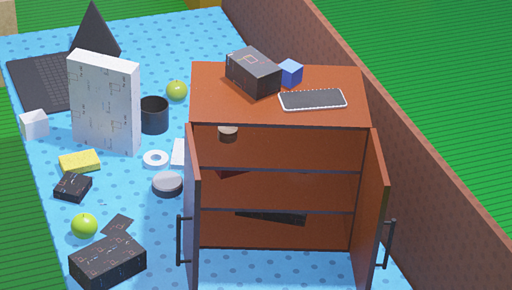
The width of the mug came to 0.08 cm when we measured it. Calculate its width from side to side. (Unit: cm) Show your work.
0.08 cm can't be right, so I'll go by the picture.
Distance: about 269.7 cm
Edge pixels: (140, 115), (168, 115)
Size in pixels = 168 - 140 = 28 px
Focal length: about 930 px
Physical size = distance * size in pixels / focal length = 269.7 * 28 / 930 = 8.1 cm
